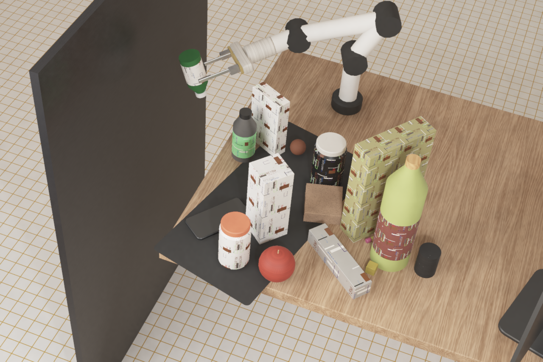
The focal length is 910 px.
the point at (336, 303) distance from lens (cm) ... 195
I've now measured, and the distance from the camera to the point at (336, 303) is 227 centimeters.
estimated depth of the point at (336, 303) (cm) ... 227
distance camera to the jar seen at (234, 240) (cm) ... 223
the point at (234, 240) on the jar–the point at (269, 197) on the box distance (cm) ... 14
